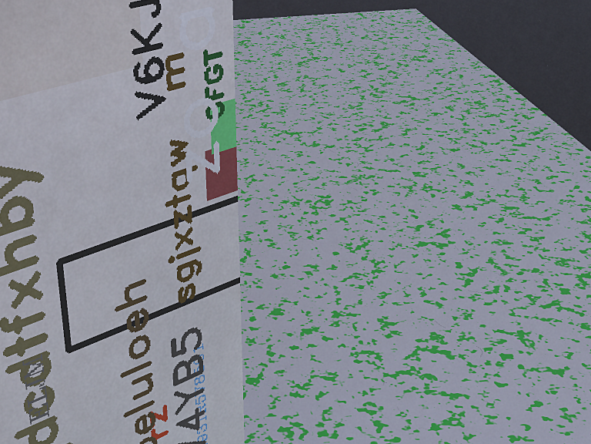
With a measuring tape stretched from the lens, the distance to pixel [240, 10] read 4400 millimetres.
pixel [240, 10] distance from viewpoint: 4400 millimetres
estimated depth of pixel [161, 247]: 249 millimetres
